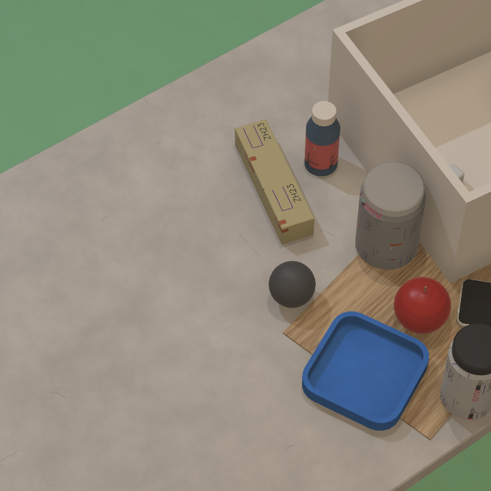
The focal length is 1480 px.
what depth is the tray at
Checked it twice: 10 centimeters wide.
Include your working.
Physical size ≈ 10.0 cm (given)
Edge pixels: (318, 346), (412, 393)
Size in pixels = √((412 - 318)² + (393 - 346)²) = 105 px
Distance = focal length · physical size / size in pixels = 1480 · 10.0 / 105 = 141.0 cm
